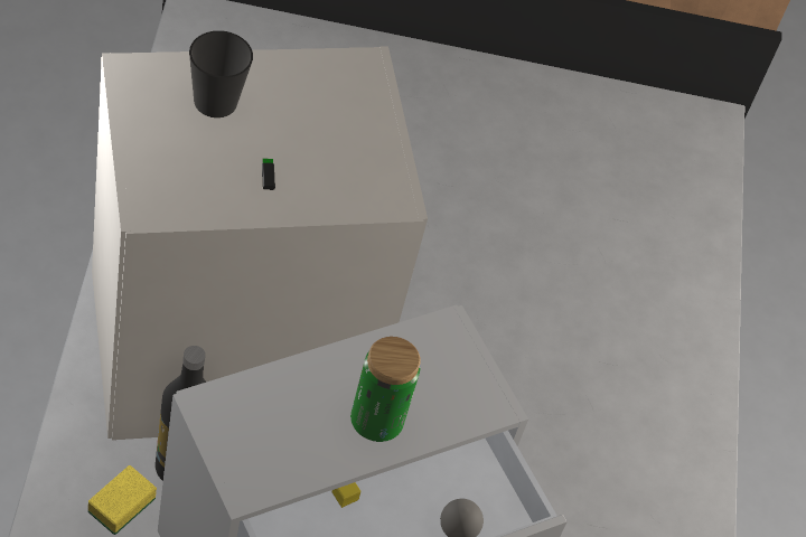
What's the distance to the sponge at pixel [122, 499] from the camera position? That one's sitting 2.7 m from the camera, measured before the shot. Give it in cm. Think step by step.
Distance from the camera = 270.0 cm (your figure)
So the depth is 270.0 cm.
